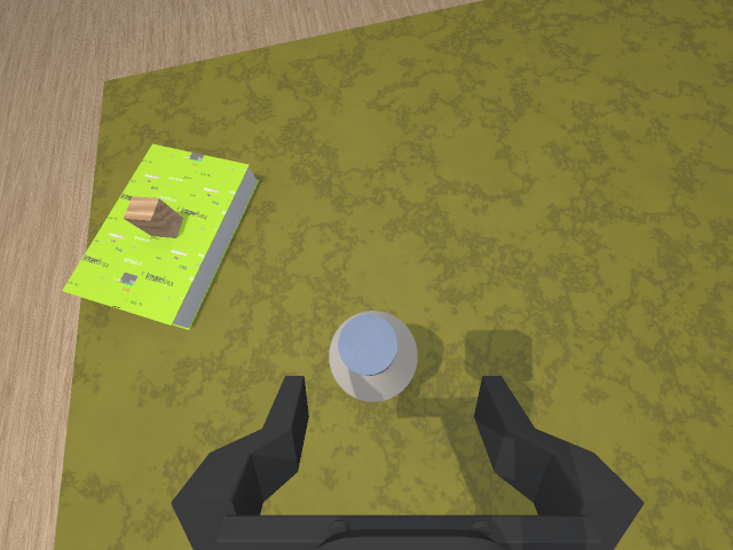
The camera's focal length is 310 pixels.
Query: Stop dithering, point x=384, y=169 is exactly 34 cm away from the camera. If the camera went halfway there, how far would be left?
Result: 17 cm
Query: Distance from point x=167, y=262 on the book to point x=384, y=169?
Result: 23.4 cm
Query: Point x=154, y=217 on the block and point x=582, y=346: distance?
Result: 38.4 cm
